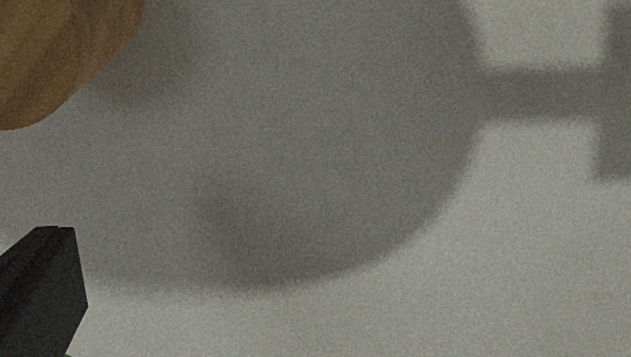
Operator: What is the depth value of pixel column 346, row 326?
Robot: 170mm
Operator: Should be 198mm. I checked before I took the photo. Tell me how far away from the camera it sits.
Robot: 198mm
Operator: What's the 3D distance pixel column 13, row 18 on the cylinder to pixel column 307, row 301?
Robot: 100mm
